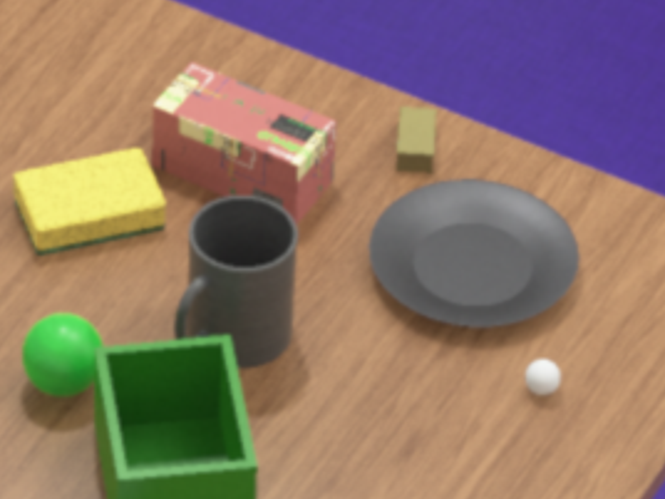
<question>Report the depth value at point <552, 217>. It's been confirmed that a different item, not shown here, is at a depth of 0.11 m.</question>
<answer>about 3.7 m</answer>
